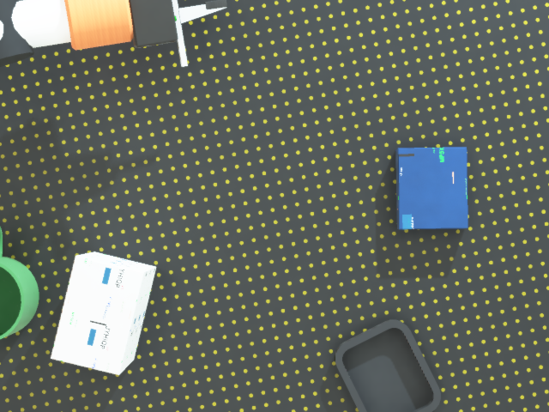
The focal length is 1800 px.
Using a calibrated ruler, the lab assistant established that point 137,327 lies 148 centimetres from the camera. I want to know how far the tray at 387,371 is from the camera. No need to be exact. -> 153 centimetres.
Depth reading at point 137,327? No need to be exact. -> 148 centimetres.
